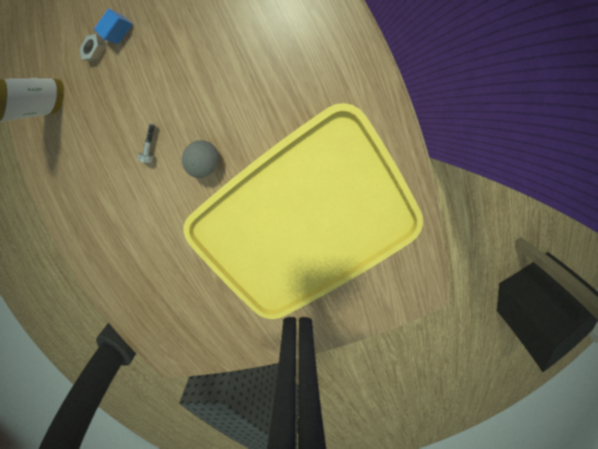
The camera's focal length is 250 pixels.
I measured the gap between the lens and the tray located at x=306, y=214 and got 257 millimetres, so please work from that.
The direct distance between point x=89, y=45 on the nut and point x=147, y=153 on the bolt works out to 178 millimetres.
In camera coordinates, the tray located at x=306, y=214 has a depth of 257 millimetres.
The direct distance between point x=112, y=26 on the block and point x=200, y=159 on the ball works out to 192 millimetres.
